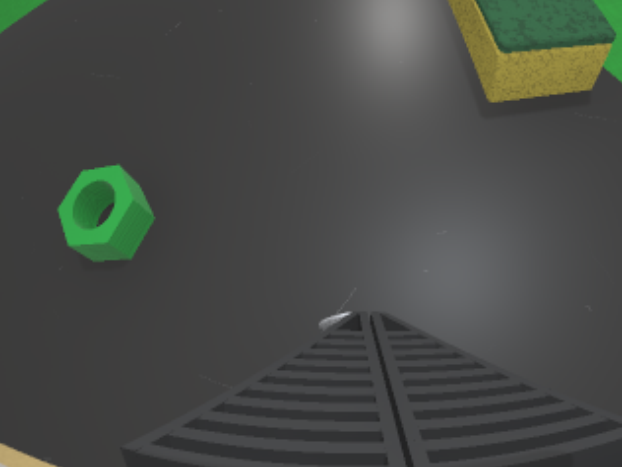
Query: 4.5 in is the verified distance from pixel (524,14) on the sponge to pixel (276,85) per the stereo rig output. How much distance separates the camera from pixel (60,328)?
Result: About 6.4 in.
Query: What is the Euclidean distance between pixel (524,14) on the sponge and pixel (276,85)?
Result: 4.5 in.
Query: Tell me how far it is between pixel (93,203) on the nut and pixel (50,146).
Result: About 2.5 in.
